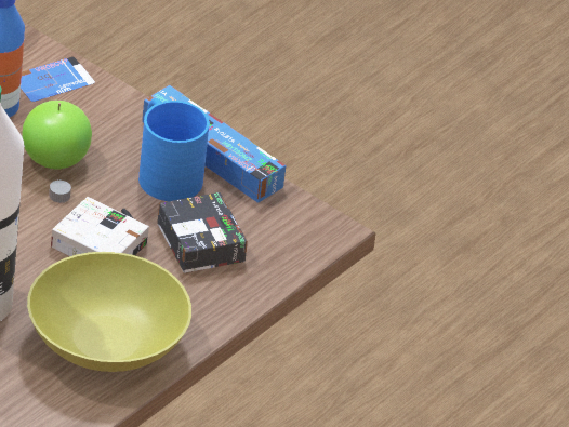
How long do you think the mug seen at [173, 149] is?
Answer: 0.12m
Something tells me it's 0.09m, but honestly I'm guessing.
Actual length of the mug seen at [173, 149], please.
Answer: 0.12m
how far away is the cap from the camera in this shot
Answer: 5.73m
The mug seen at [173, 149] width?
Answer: 0.07m
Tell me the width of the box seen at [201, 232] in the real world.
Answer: 0.08m
